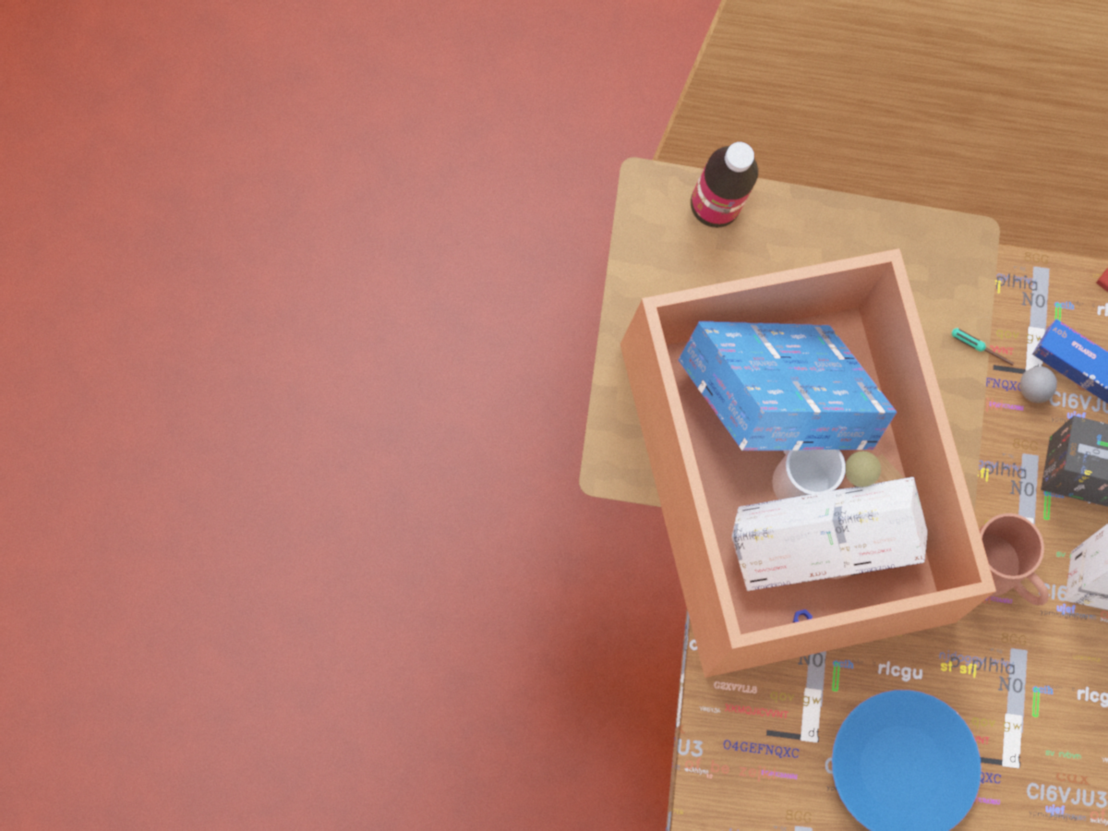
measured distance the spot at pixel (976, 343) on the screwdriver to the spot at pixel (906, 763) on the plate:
50 centimeters
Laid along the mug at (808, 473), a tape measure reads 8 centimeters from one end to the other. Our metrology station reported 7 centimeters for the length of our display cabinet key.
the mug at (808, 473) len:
8 centimeters
